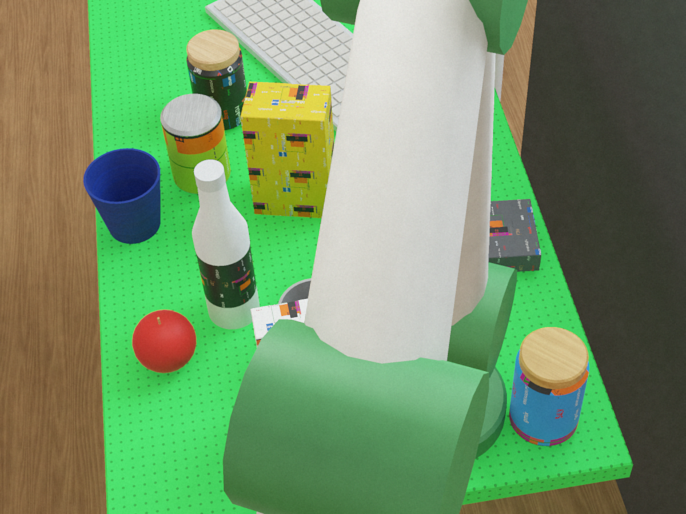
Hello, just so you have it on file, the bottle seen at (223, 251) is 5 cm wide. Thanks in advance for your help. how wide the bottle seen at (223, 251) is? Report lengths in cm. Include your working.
Physical size = 5.0 cm (as stated)
Answer: 5.0 cm
